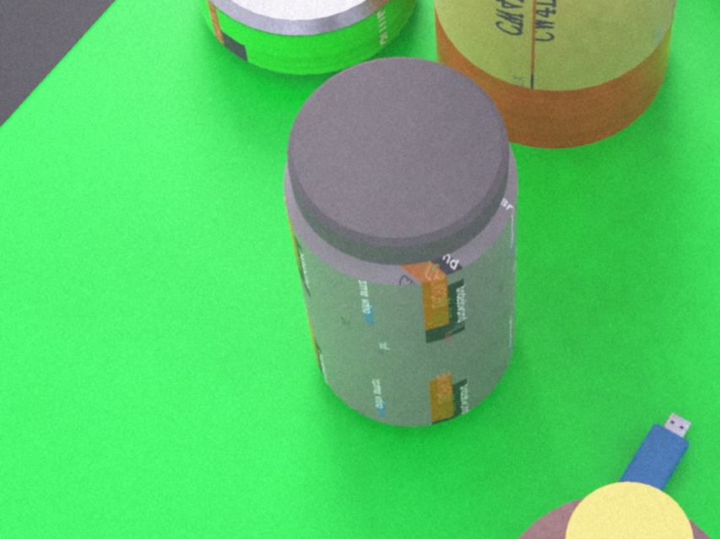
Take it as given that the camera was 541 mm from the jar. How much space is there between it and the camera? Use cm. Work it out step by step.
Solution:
Depth = 54.1 cm (your figure)
So the depth is 54.1 cm.
